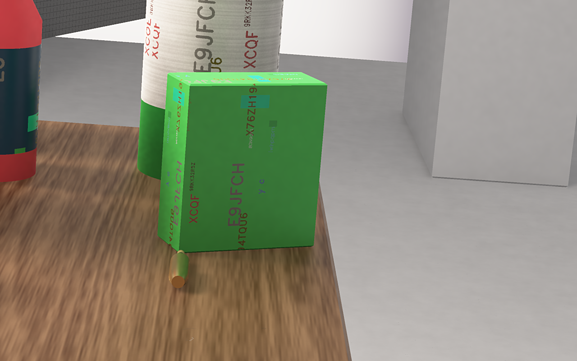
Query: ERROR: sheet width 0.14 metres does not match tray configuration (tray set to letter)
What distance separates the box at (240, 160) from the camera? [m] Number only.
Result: 0.787
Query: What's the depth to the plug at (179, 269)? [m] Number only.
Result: 0.732
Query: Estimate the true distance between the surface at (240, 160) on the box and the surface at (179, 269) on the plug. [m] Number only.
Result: 0.077
